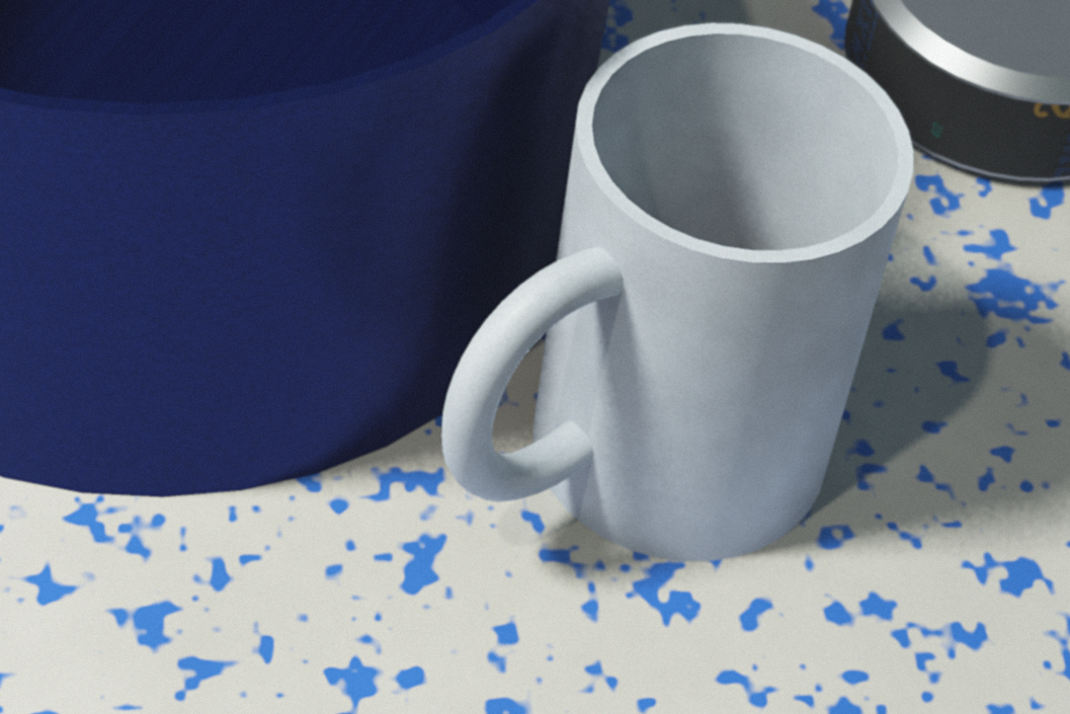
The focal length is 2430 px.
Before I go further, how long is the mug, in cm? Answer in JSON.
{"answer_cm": 11.4}
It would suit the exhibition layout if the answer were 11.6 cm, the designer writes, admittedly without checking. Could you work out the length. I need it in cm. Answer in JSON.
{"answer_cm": 11.4}
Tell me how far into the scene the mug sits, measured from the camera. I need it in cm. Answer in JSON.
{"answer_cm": 46.8}
